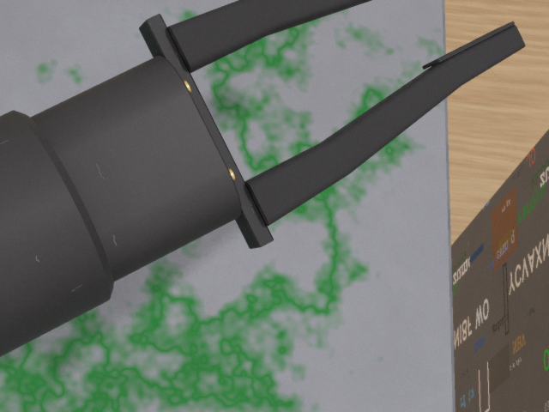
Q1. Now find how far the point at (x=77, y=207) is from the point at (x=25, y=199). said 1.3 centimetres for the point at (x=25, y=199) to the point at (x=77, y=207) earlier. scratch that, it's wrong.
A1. Approx. 1.7 centimetres

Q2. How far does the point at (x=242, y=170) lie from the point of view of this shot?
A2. Approx. 75.7 centimetres

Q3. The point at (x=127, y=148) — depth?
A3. Approx. 54.5 centimetres

